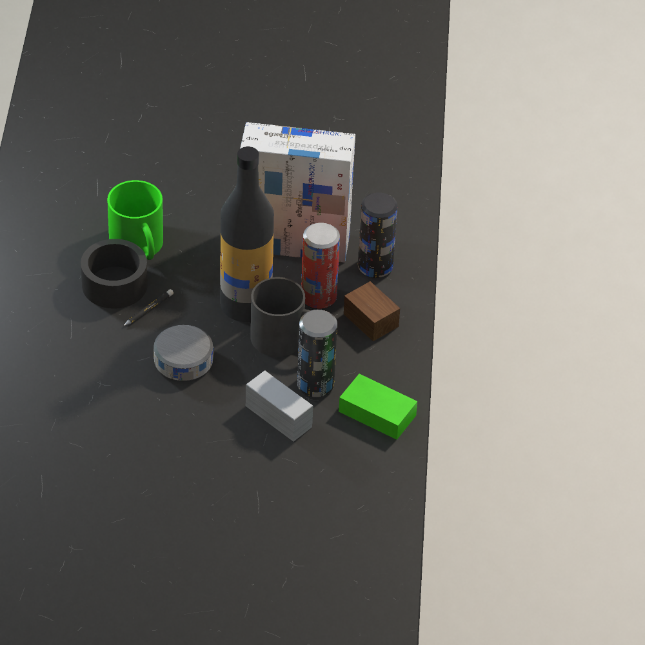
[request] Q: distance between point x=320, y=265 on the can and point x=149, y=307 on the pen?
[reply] about 0.26 m
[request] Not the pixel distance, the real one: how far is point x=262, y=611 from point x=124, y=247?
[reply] about 0.67 m
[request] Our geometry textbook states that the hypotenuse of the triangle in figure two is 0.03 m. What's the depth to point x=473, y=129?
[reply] about 5.13 m
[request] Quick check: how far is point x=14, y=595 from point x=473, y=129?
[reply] about 2.09 m
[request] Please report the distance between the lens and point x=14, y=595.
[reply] about 3.32 m
